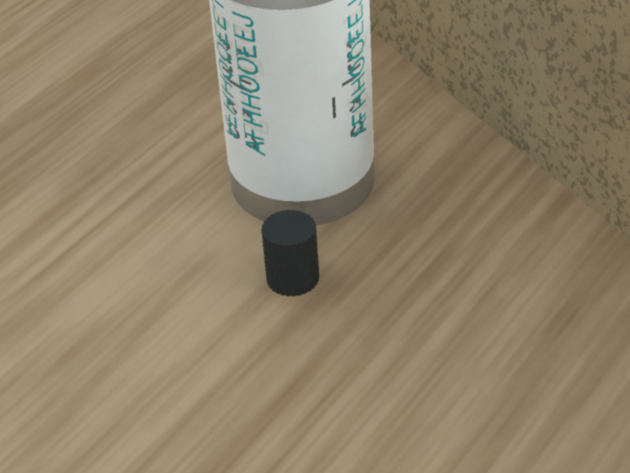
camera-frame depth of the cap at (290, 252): 60.1 centimetres.
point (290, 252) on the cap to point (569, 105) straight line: 14.1 centimetres.
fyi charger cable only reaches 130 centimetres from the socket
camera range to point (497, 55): 66.9 centimetres.
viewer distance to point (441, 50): 71.1 centimetres.
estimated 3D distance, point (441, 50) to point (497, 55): 4.8 centimetres.
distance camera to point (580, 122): 63.2 centimetres.
